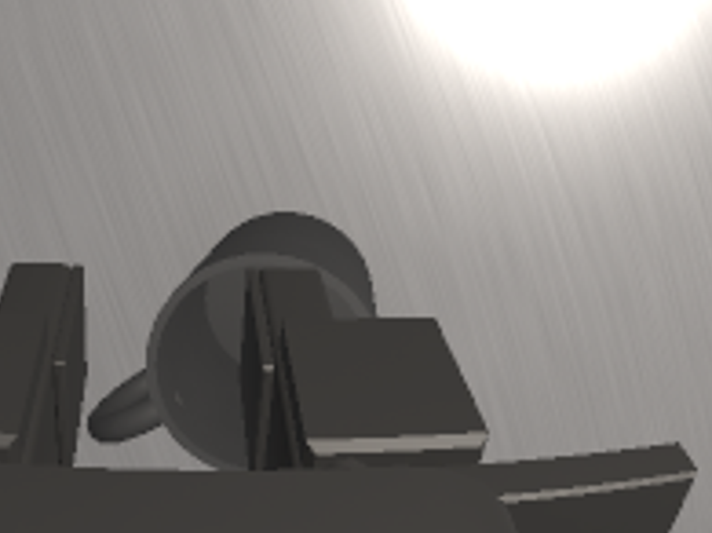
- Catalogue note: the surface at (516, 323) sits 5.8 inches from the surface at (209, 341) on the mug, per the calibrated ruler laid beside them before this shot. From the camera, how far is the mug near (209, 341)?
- 15.7 inches
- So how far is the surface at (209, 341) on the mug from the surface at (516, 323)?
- 5.8 inches
